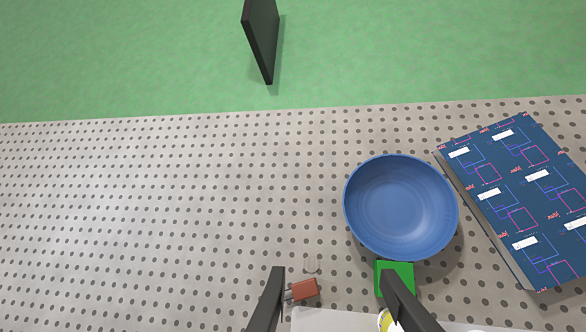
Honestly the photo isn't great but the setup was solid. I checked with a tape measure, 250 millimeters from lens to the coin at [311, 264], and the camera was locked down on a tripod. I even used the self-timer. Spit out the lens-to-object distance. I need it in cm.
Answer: 25
